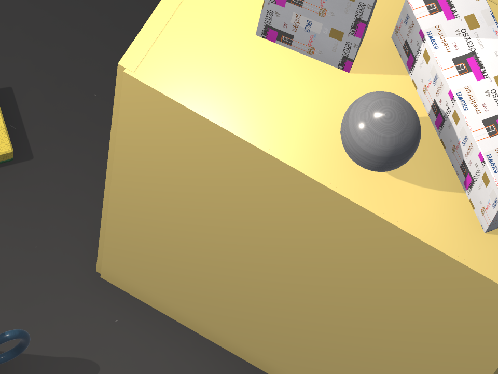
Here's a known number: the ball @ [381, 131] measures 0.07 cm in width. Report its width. 0.07 cm can't be right. It looks like about 0.07 meters.
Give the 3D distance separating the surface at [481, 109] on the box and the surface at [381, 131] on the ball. 0.08 meters.
